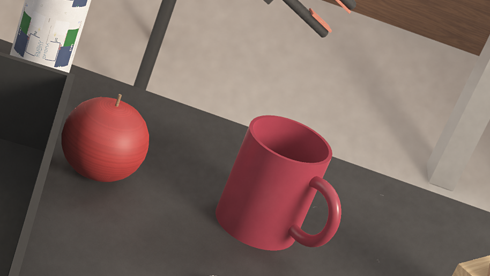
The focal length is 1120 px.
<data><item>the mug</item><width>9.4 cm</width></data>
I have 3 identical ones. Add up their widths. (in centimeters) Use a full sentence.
It works out to 28.2 cm.

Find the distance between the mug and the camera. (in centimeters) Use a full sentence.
The depth of the mug is 86.9 cm.

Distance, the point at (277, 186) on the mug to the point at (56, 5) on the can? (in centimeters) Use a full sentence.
The point at (277, 186) on the mug and the point at (56, 5) on the can are 23.9 cm apart.

